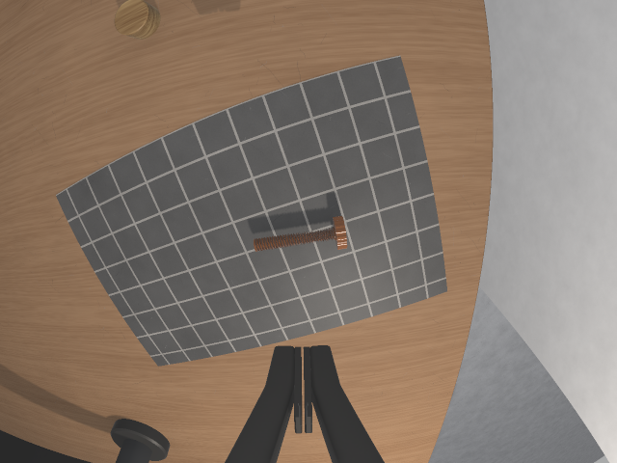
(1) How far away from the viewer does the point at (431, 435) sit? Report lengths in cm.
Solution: About 37 cm.
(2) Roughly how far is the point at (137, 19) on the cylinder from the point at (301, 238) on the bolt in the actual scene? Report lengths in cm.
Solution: About 19 cm.
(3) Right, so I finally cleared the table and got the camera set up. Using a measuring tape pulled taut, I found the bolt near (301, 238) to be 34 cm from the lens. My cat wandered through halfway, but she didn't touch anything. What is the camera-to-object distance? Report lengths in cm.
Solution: 34 cm.
